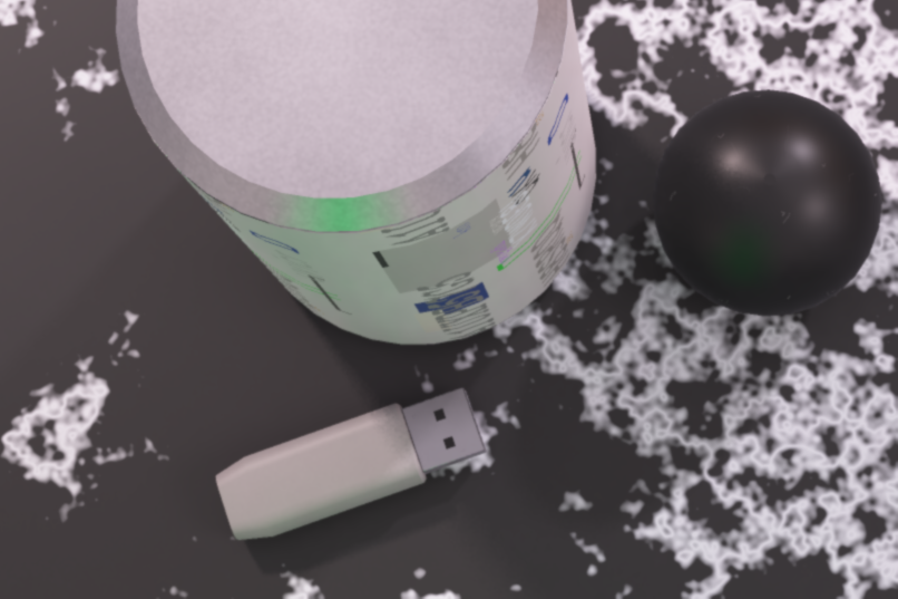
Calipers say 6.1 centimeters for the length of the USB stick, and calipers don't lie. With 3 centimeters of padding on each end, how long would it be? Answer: 12.1 centimeters
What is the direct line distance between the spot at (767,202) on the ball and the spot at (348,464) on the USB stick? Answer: 11.5 centimeters
